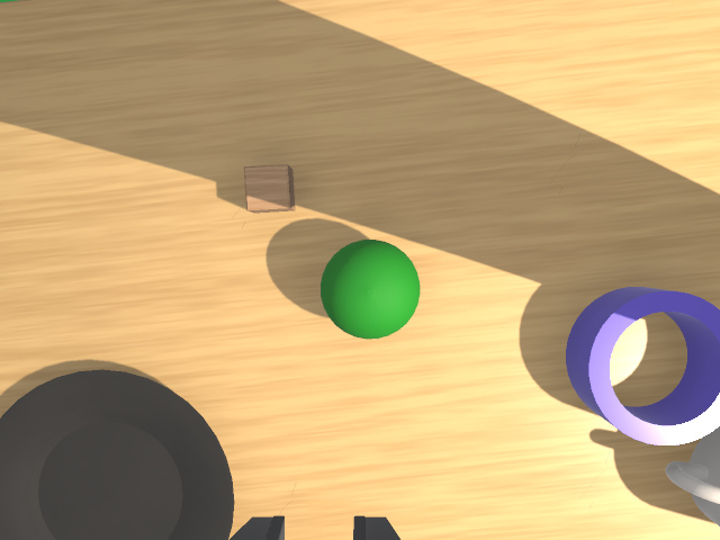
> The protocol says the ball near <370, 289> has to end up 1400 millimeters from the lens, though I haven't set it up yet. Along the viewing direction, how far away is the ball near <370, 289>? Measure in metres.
0.381 m
